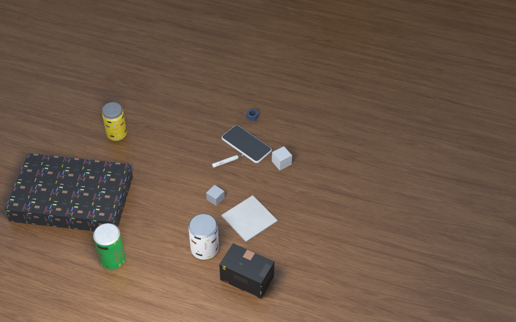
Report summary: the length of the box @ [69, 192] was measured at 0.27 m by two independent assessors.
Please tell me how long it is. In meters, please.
0.27 m
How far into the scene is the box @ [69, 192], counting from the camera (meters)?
1.9 m
